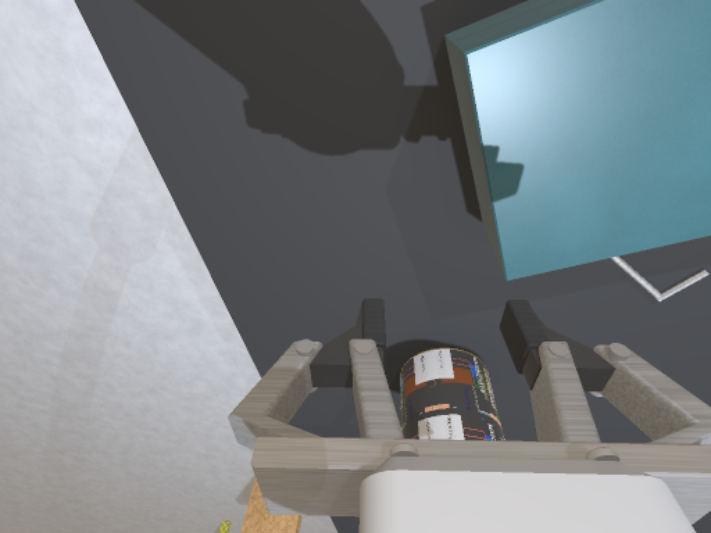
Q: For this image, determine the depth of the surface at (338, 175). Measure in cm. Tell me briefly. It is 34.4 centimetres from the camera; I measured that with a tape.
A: The distance between the lens and the surface at (338, 175) is 34.4 centimetres.
